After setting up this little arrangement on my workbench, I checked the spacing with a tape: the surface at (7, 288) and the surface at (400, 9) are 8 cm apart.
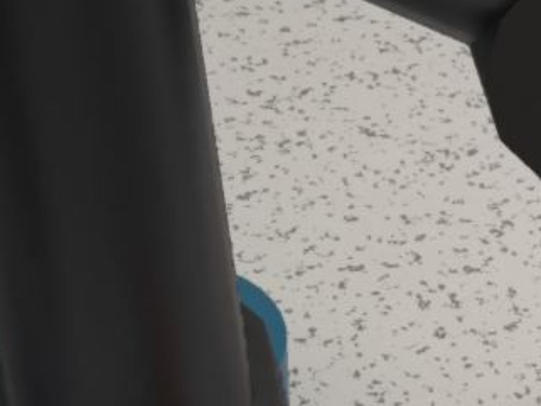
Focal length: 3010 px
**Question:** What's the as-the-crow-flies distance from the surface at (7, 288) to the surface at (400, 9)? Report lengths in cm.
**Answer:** 8

